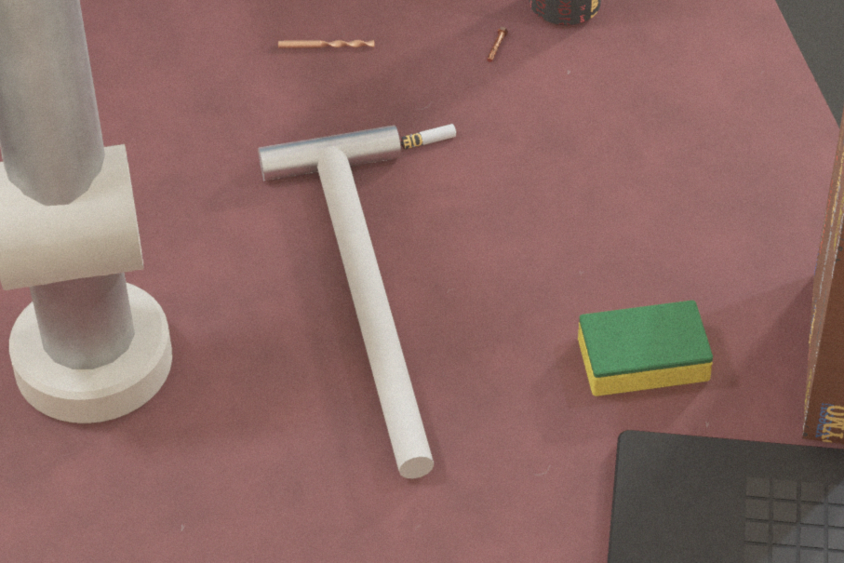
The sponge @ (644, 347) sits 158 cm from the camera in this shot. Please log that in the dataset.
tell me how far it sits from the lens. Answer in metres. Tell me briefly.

I'll go with the given 1.58 m.

